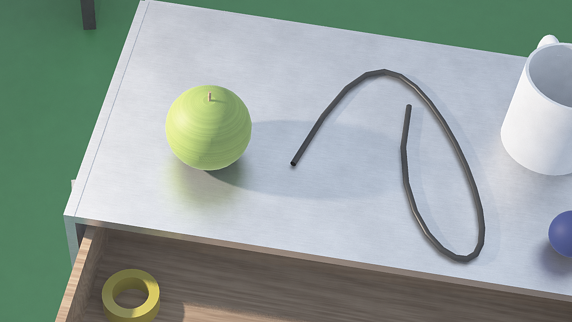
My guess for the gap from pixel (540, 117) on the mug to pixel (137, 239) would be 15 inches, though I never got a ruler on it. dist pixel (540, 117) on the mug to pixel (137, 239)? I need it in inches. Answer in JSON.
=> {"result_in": 14.9}
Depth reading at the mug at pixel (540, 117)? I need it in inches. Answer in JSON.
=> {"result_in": 32.8}
